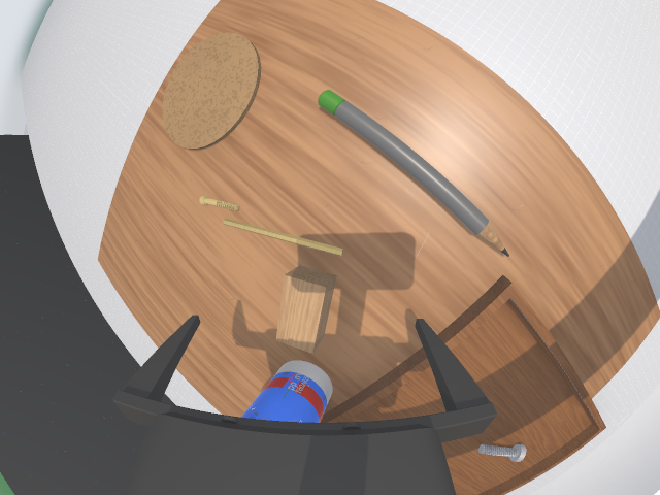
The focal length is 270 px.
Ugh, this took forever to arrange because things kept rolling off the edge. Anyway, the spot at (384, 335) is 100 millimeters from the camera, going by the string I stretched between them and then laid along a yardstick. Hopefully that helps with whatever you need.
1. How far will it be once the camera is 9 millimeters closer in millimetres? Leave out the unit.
91
